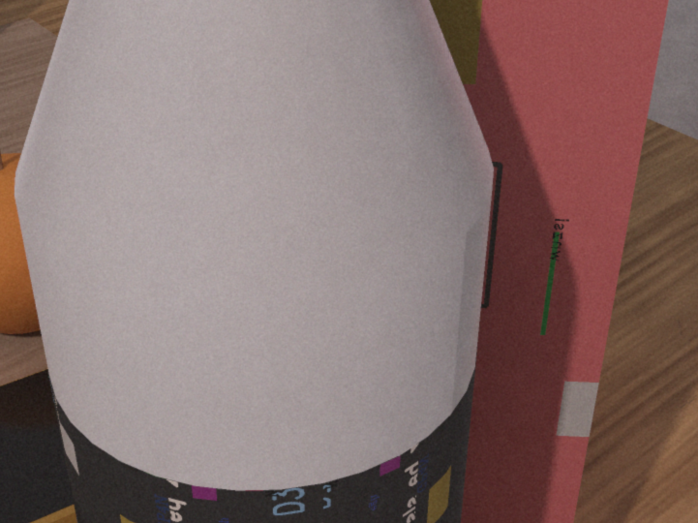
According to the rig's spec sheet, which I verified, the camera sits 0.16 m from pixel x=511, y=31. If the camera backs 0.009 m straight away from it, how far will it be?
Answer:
0.169 m
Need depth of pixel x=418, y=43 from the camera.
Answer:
0.121 m
